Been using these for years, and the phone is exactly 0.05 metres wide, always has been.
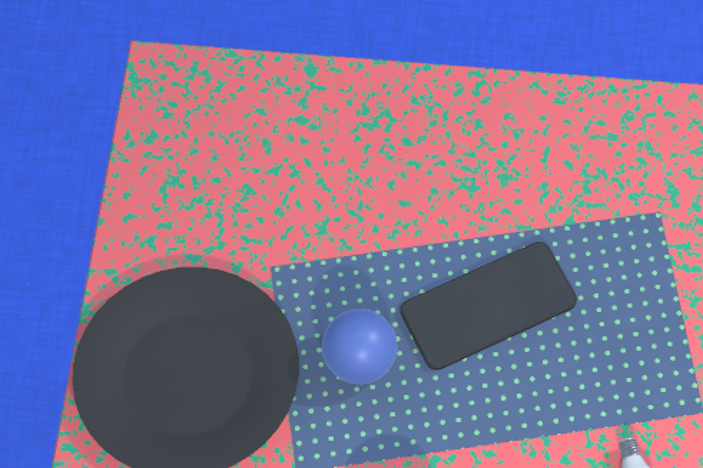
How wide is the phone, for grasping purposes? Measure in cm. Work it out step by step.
True size: about 5.0 cm, as given
No estimate is needed, so the answer is 5.0 cm.
